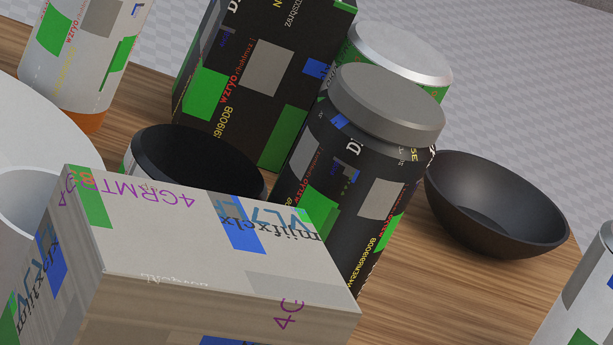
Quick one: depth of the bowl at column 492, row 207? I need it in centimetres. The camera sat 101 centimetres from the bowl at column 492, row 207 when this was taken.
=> 101
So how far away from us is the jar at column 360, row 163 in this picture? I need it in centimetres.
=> 76.1
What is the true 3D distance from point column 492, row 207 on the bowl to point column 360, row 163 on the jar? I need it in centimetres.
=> 26.9
